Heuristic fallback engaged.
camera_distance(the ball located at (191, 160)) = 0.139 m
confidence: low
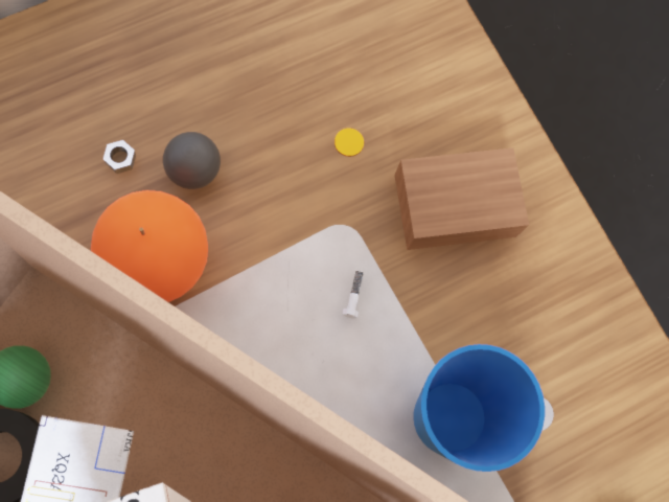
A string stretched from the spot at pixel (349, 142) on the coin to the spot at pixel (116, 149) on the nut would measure 0.167 m.
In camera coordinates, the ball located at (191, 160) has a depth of 0.589 m.
